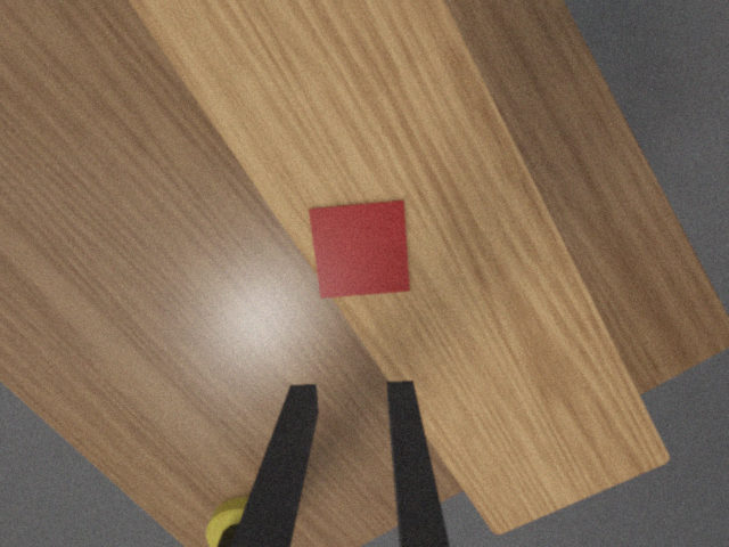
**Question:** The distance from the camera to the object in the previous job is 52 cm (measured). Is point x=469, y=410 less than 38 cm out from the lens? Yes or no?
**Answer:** No.

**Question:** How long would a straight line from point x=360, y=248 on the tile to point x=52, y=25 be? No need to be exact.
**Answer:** 33 cm.

